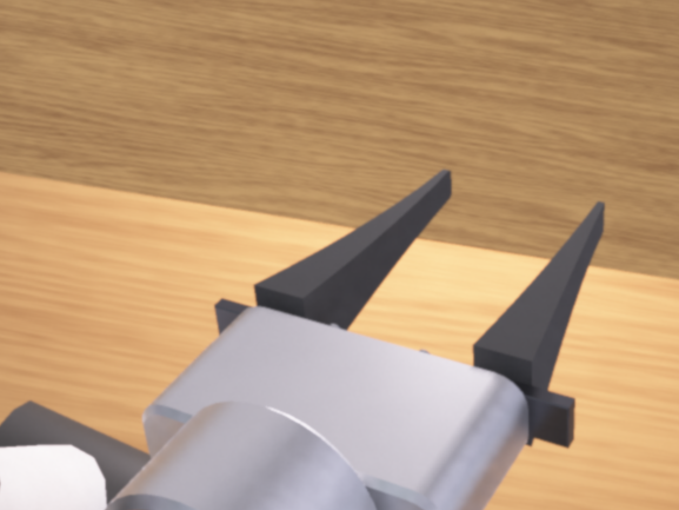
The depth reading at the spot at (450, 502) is 14.2 inches.
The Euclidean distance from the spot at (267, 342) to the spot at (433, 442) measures 2.9 inches.
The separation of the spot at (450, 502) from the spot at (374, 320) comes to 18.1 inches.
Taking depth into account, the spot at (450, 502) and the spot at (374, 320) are 18.1 inches apart.
